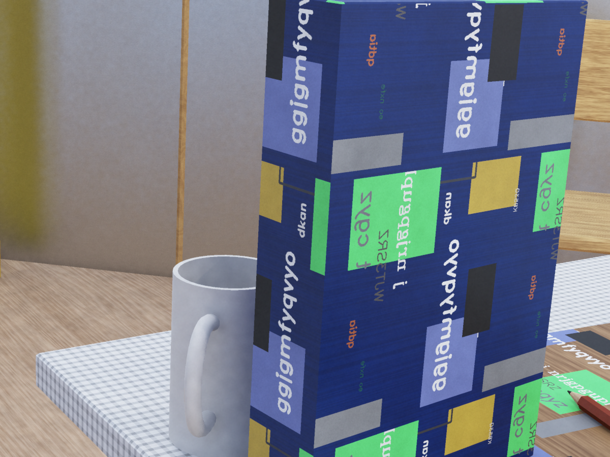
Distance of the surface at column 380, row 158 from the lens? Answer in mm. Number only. 548
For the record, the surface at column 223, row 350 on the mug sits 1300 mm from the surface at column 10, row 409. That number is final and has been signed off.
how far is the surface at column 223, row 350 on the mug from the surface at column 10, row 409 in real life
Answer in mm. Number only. 1300
